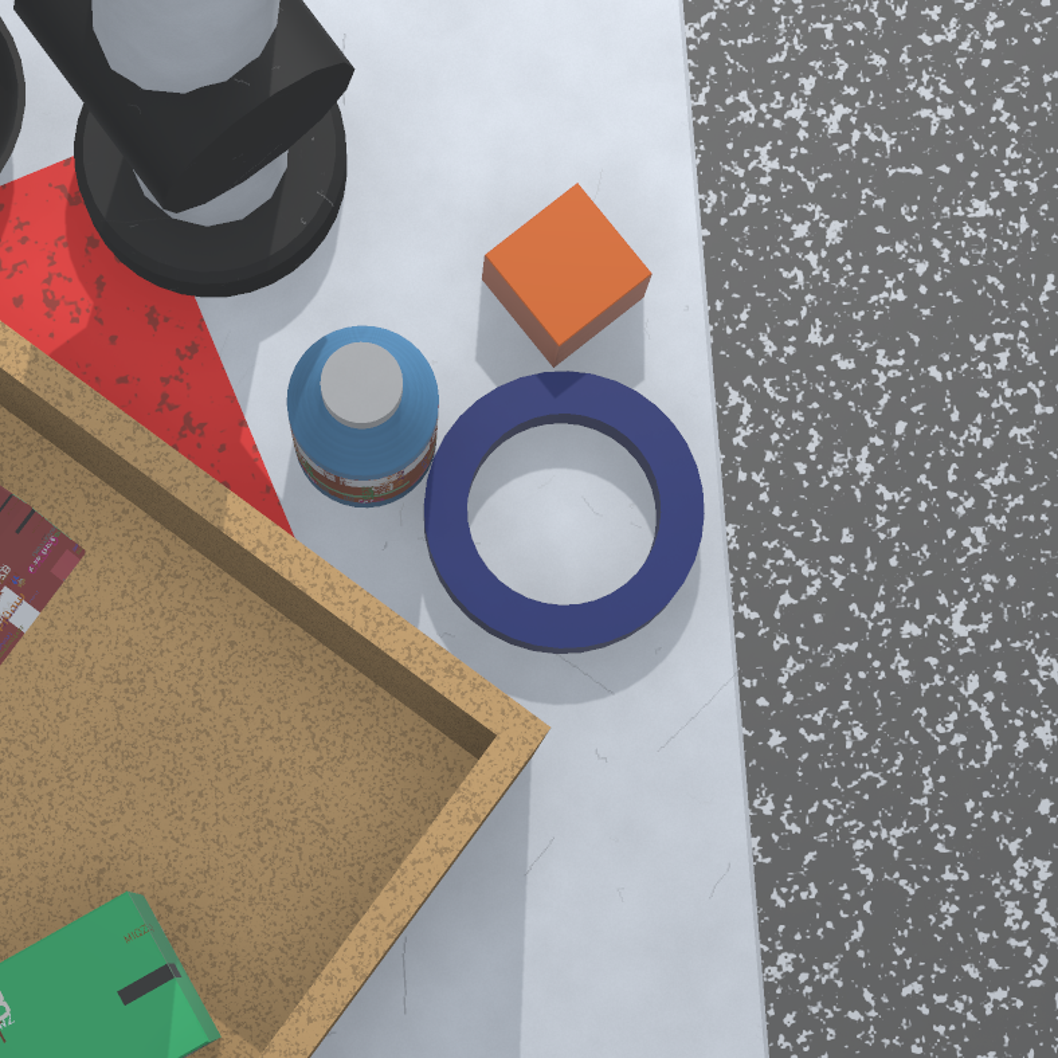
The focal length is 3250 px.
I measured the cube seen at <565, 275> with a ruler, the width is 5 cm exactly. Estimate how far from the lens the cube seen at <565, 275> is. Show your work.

Real size ≈ 5.0 cm, as given
Edge pixels: (513, 316), (618, 232)
Size in the image = sqrt((618 - 513)^2 + (316 - 232)^2) = 134 px
Depth = focal length * real size / size in the image = 3250 * 5.0 / 134 = 121.3 cm
